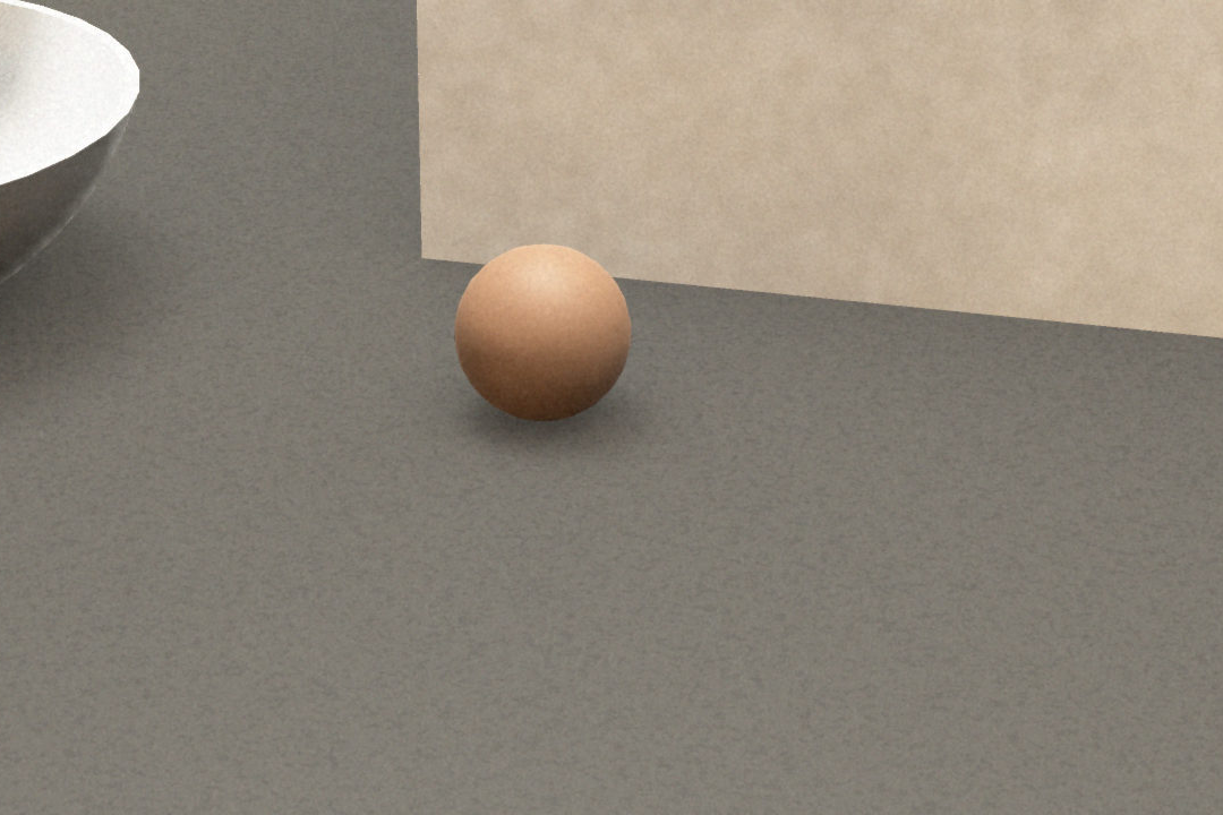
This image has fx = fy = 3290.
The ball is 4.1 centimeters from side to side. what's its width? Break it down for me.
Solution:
Actual size ≈ 4.1 cm (from the question)
There's nothing to calculate: the width is 4.1 cm.
